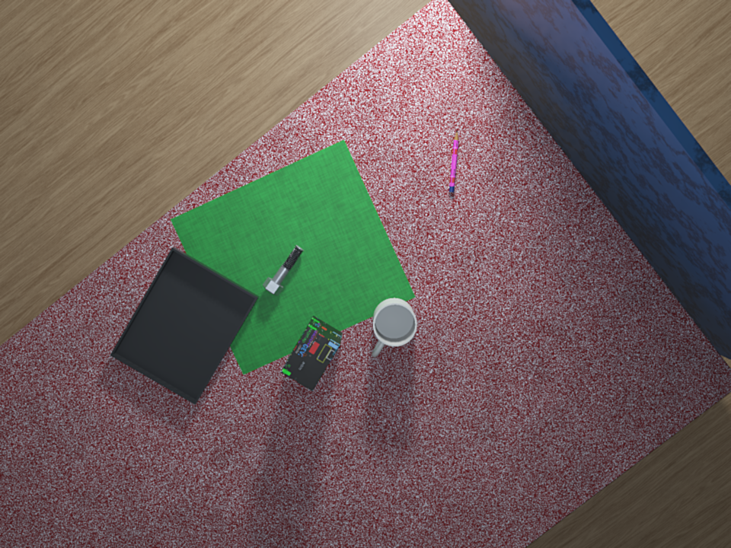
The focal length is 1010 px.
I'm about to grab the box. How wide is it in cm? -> 7cm
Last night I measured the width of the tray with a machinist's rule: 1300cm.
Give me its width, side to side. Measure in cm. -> About 19cm, going by the photo. Is 1300cm a typo?
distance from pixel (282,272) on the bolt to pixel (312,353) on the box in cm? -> 20cm
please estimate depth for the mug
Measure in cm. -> 191cm
